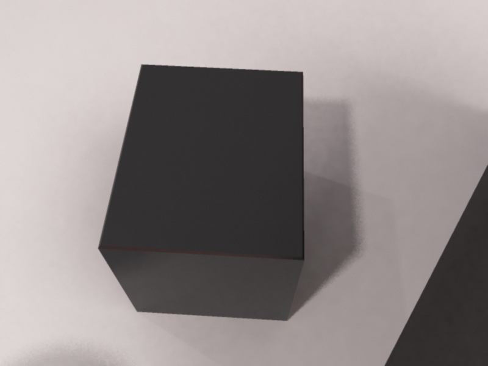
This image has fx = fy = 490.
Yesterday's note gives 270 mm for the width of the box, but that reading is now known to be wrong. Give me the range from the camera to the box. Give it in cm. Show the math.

Real span ≈ 7.2 cm
Edge pixels: (112, 187), (303, 196)
Span in the image = √((303 - 112)² + (196 - 187)²) = 191 px
Distance from the camera = focal length × real span / span in the image = 490 × 7.2 / 191 = 18.5 cm
